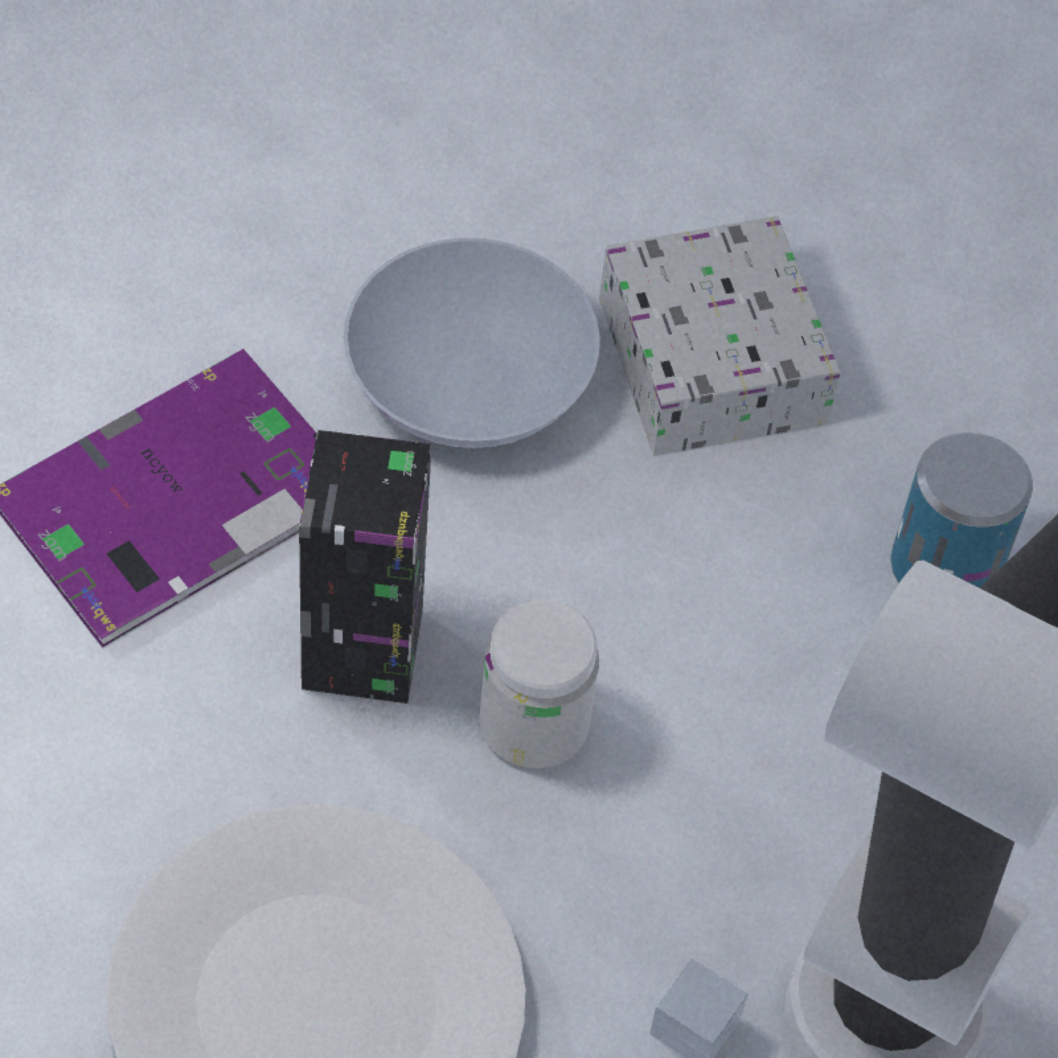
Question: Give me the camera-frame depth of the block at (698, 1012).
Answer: Roughly 1.67 meters.

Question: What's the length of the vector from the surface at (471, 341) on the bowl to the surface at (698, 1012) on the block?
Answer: Roughly 0.55 meters.

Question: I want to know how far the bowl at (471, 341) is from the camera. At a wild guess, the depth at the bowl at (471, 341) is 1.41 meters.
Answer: Roughly 2 meters.

